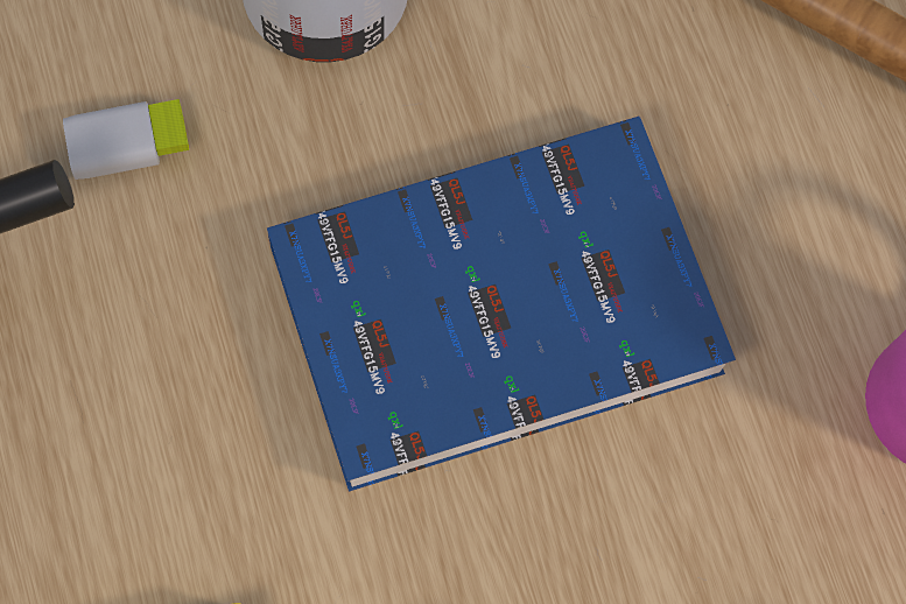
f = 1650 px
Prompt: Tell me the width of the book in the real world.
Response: around 12.4 centimetres

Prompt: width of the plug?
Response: around 3 centimetres

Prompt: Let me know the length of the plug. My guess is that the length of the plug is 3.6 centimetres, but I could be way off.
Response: around 5.5 centimetres

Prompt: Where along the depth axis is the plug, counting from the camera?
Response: around 76.2 centimetres

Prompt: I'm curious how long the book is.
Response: around 17.9 centimetres

